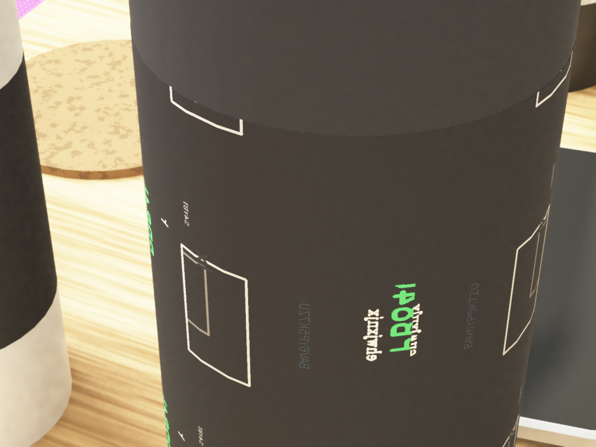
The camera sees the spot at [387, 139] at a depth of 22.3 cm.
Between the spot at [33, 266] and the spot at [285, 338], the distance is 11.5 cm.
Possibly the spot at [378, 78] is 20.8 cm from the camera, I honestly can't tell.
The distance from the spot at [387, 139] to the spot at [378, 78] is 1.2 cm.
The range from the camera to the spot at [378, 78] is 21.6 cm.
